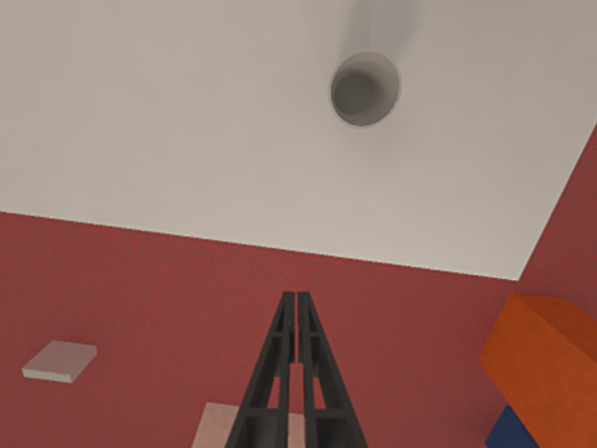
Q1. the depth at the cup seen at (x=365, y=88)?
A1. 38.5 cm

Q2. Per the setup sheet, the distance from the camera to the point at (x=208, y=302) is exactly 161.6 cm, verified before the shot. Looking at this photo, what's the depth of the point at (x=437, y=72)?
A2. 38.2 cm

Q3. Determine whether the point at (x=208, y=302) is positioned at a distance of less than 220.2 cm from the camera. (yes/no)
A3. Yes

